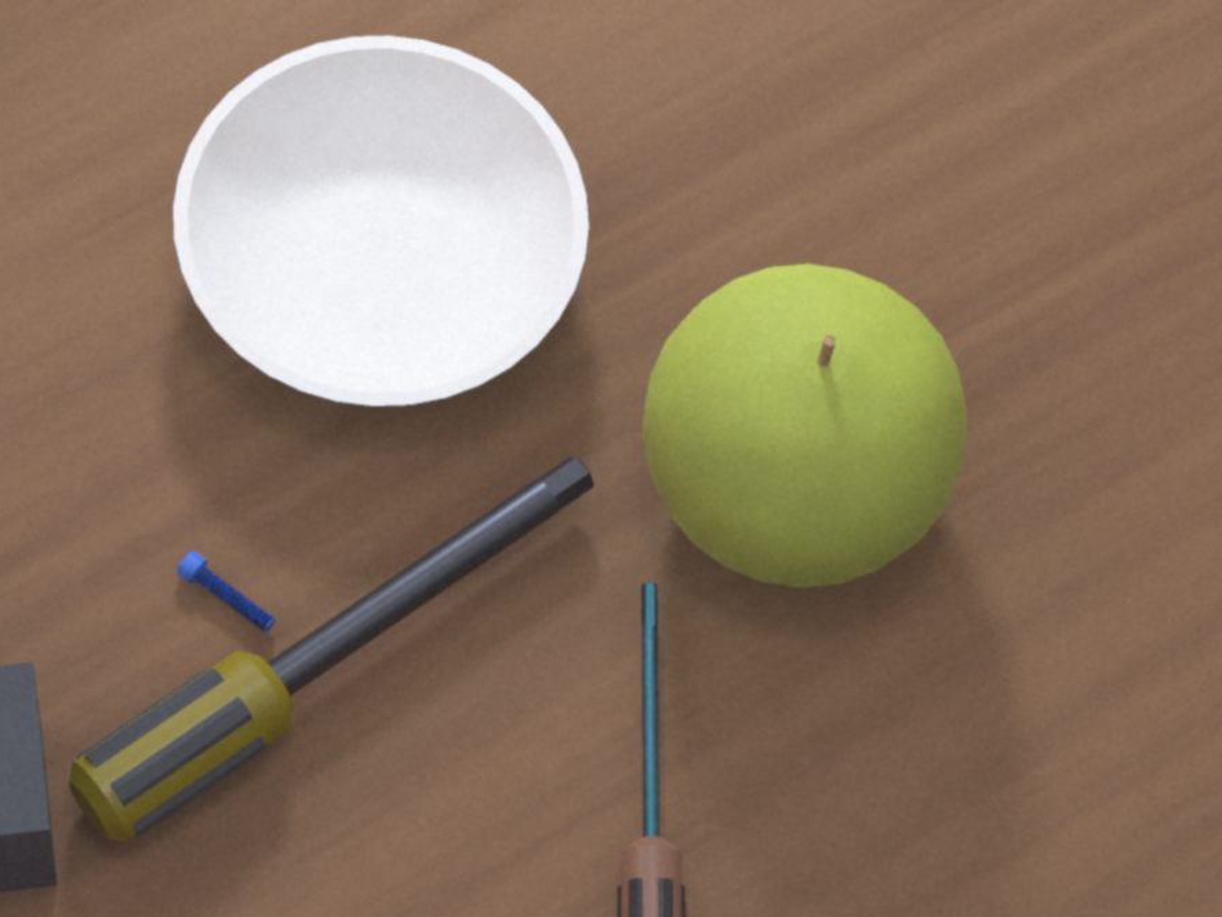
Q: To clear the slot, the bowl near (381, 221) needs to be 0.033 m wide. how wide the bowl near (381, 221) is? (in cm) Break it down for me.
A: Distance ~ 89.4 cm
Edges: (175, 195), (586, 246)
Apparent size = sqrt((586 - 175)**2 + (246 - 195)**2) = 414 px
Focal length ~ 4130 px
Physical size = distance * apparent size / focal length = 89.4 * 414 / 4130 = 9.0 cm
